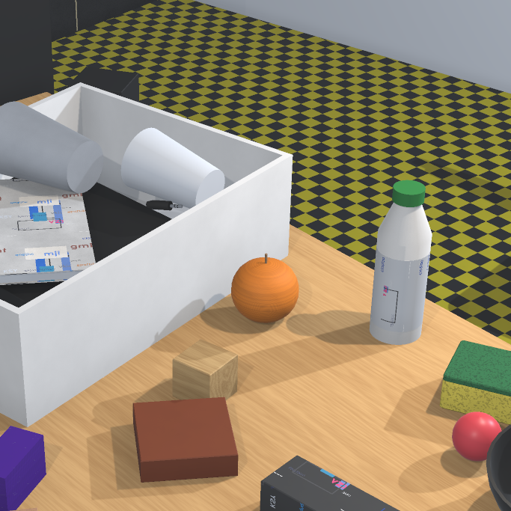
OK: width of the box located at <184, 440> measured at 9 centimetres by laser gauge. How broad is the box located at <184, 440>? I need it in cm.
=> You said it's 9 centimetres.
